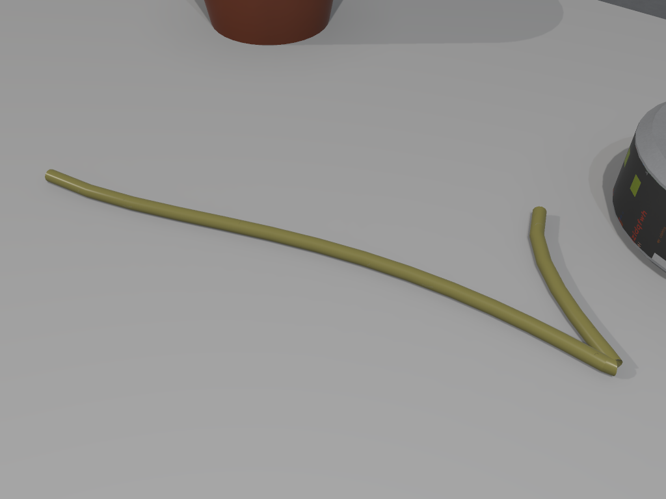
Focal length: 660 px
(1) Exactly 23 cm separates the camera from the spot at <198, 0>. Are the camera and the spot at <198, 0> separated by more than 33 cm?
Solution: no
